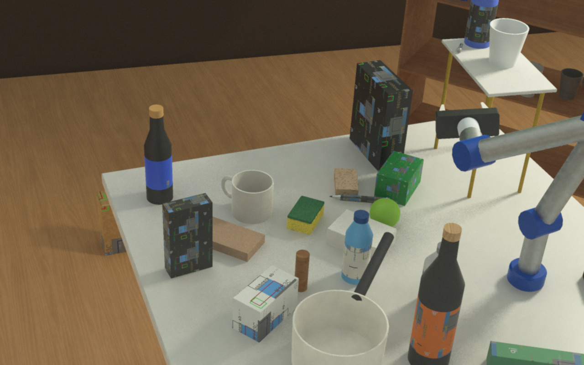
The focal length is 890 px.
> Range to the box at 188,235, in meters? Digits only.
1.74
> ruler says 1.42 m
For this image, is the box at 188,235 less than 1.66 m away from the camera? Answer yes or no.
Yes.
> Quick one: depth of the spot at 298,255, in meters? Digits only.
1.4
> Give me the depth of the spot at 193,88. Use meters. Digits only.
3.52
